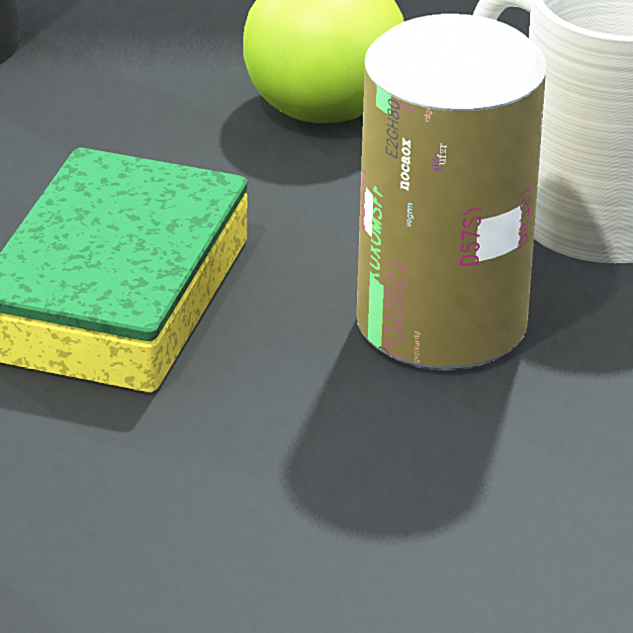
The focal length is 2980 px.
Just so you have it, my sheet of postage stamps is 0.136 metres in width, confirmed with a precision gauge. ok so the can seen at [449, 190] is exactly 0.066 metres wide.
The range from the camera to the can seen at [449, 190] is 1.097 metres.
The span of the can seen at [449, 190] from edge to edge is 0.066 metres.
